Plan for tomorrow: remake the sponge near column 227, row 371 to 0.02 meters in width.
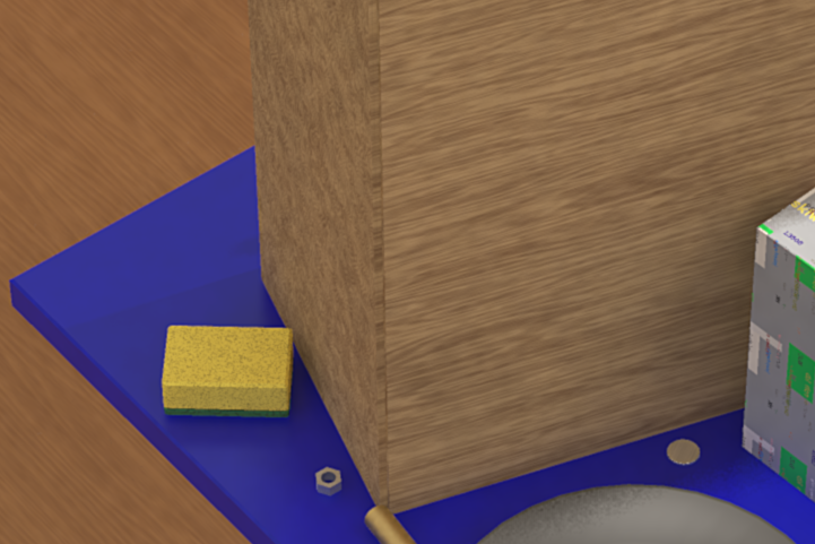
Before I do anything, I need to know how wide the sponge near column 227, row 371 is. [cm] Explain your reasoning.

Depth ≈ 289.3 cm
Edges: (226, 416), (228, 327)
Size in the image = sqrt((228 - 226)^2 + (416 - 327)^2) = 89 px
Focal length ≈ 4220 px
Actual size = depth * size in the image / focal length = 289.3 * 89 / 4220 = 6.1 cm
